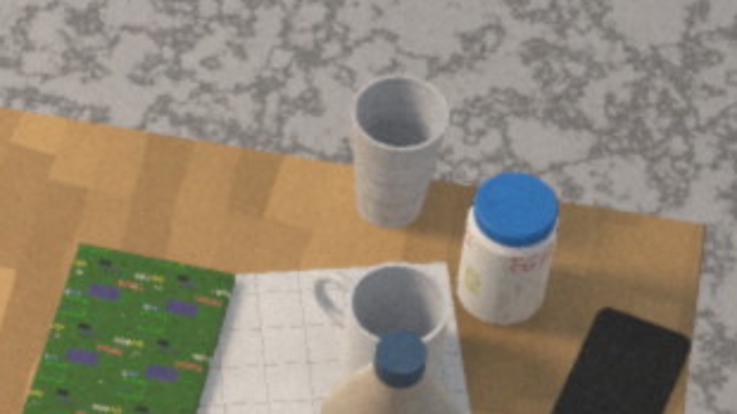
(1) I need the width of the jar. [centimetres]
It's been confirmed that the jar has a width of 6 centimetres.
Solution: 6
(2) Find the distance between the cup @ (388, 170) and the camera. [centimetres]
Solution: 162
